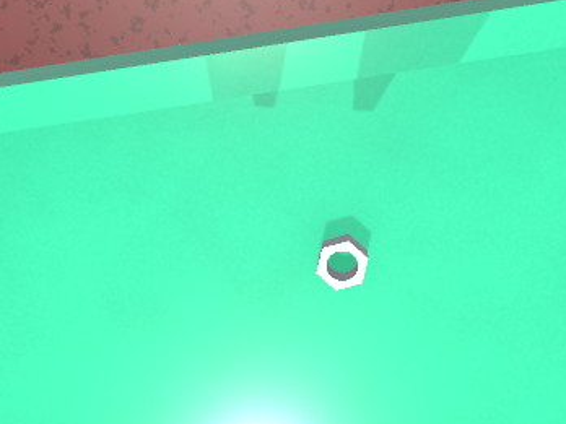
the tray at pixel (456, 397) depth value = 20.5 cm
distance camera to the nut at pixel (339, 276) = 19.5 cm
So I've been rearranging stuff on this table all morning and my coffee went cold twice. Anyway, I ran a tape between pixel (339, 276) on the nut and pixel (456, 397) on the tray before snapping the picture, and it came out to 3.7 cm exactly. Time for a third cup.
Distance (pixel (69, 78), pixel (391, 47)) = 5.3 cm
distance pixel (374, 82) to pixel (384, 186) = 2 cm
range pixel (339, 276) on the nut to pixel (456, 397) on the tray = 3.7 cm
